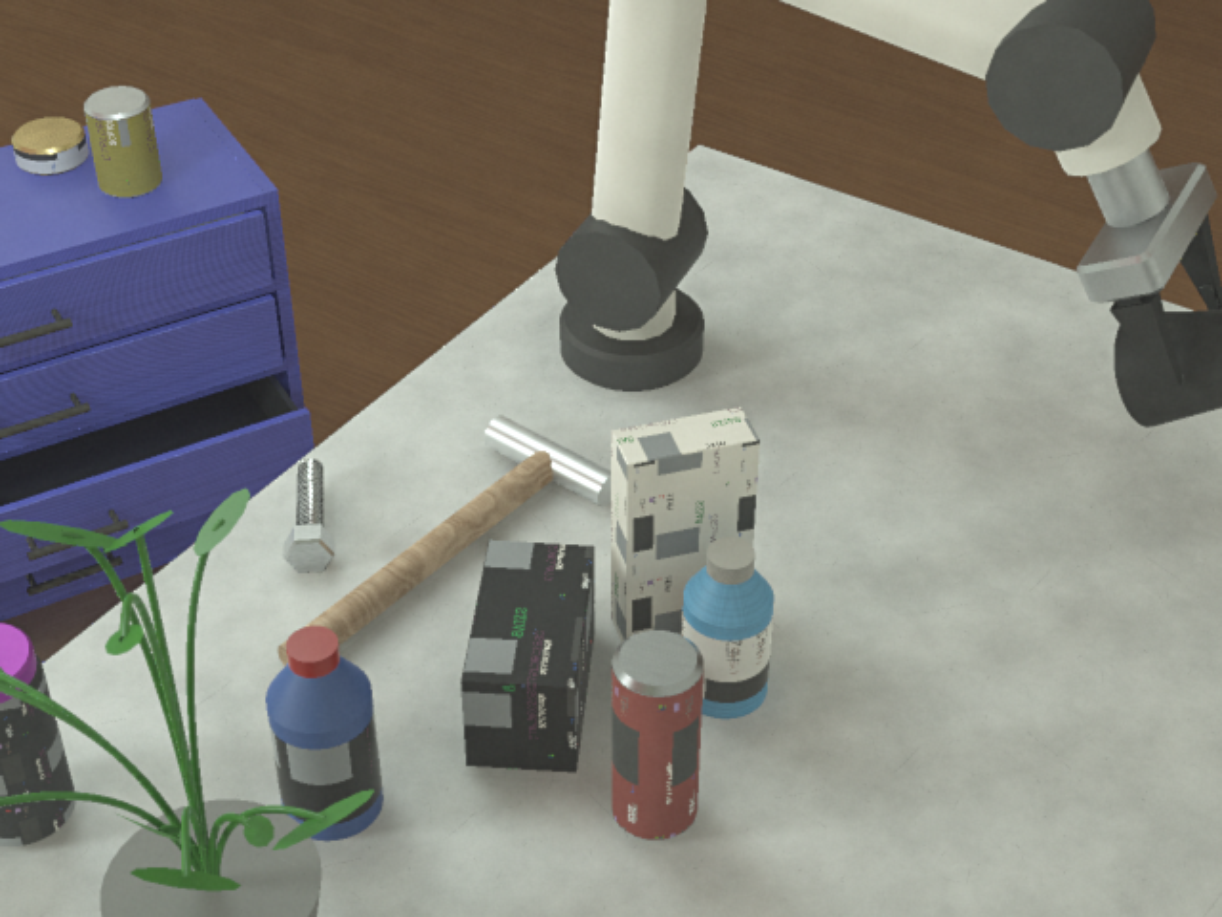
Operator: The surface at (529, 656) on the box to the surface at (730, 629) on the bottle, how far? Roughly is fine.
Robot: roughly 5 inches
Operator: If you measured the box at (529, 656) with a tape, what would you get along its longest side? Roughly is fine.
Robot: roughly 6 inches
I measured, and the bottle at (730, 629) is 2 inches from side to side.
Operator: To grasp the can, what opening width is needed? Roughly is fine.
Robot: roughly 2 inches
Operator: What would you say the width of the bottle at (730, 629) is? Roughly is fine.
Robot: 2 inches
